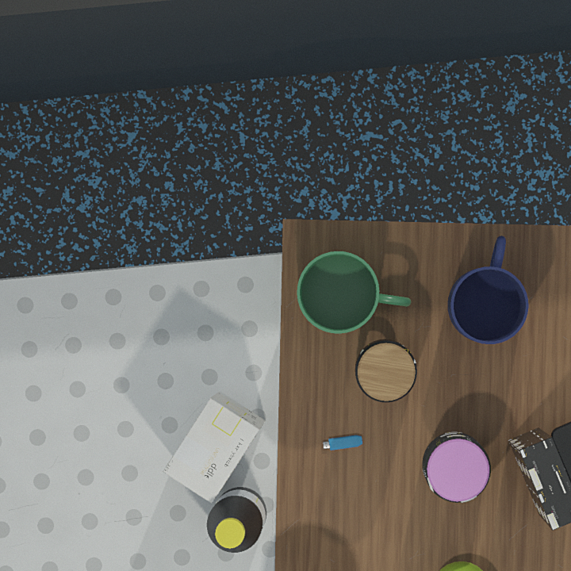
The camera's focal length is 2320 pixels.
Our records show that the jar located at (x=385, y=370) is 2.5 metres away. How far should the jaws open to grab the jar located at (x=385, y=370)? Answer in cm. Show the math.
Distance from the camera ≈ 250.0 cm, as given
Opposite edges: (355, 371), (416, 371)
Size in the image = 416 - 355 = 61 px
Actual size = distance from the camera * size in the image / focal length = 250.0 * 61 / 2320 = 6.6 cm
